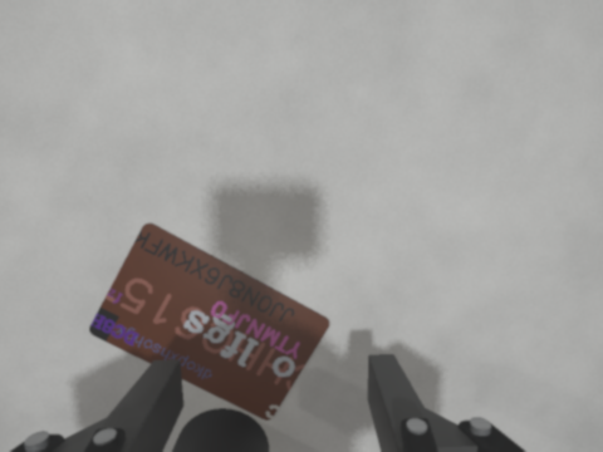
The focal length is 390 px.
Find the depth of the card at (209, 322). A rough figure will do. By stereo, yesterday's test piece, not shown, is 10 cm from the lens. roughly 16 cm
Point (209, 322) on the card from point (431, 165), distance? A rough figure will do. roughly 11 cm
